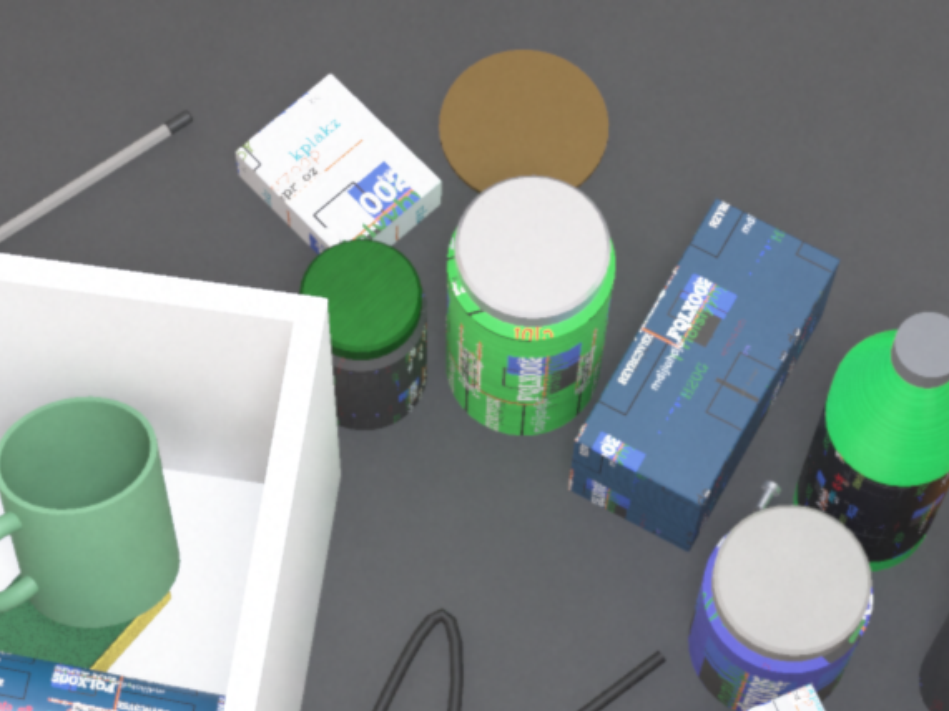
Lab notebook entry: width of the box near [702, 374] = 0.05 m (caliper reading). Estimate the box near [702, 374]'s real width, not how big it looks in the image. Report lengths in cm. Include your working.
True span = 5.0 cm (given)
Answer: 5.0 cm
